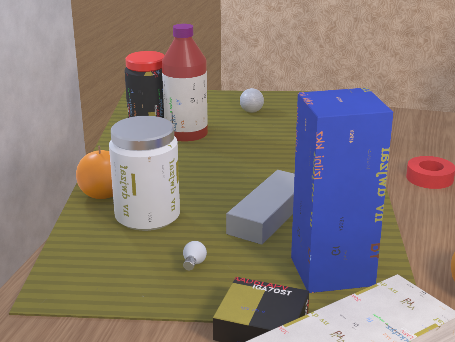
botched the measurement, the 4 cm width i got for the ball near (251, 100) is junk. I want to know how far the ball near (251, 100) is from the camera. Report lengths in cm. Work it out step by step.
Physical size: about 3.9 cm
Endpoints: (240, 100), (263, 100)
Size in pixels = 263 - 240 = 23 px
Focal length: about 730 px
Distance from the camera = focal length * physical size / size in pixels = 730 * 3.9 / 23 = 123.8 cm
